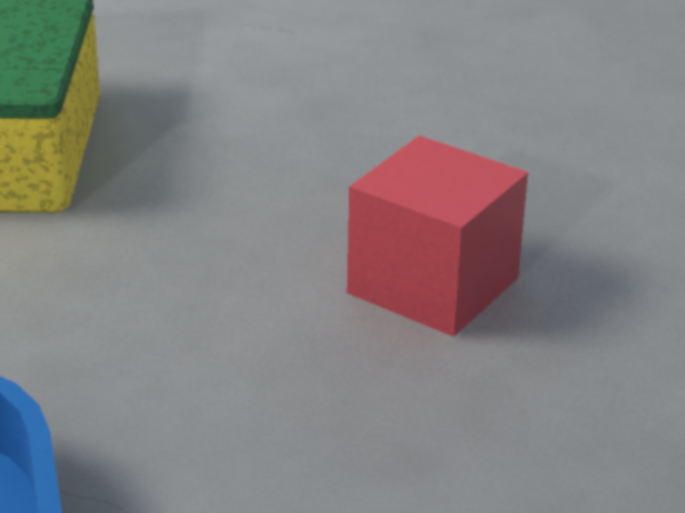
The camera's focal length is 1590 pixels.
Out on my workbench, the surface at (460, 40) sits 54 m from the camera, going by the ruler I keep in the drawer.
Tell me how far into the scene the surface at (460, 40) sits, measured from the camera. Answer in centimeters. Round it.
About 54cm, going by the photo. Is 54 m a typo?
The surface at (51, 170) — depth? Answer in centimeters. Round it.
44cm
